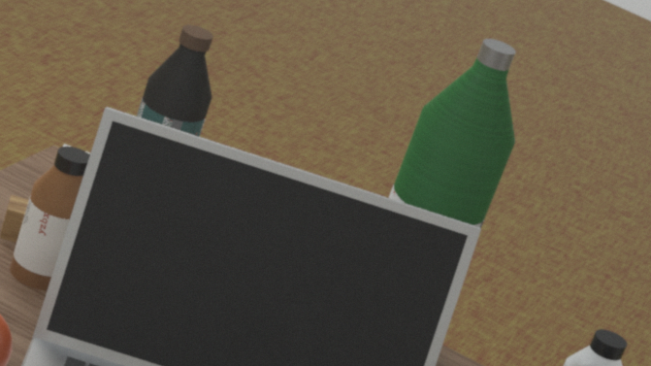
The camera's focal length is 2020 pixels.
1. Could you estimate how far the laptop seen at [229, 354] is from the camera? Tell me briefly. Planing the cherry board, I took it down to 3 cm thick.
About 169 cm.
